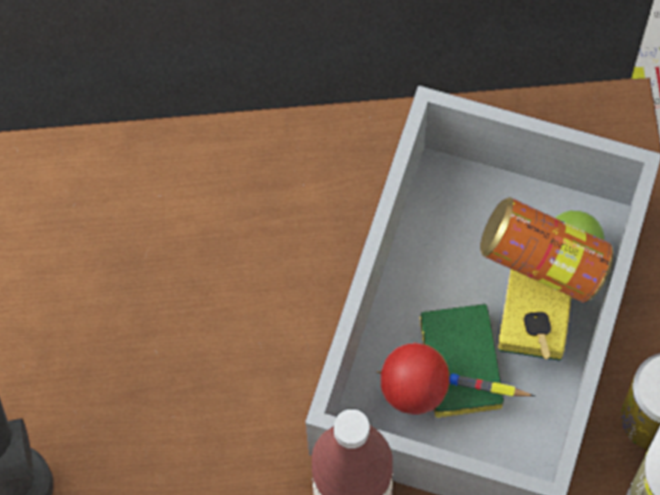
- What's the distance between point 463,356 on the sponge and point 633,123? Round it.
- 1 ft
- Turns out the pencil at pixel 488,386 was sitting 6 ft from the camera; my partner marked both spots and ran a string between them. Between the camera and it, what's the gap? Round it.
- 6 ft
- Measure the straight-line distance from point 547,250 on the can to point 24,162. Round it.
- 2 ft
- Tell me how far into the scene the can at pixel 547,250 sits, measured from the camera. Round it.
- 6 ft
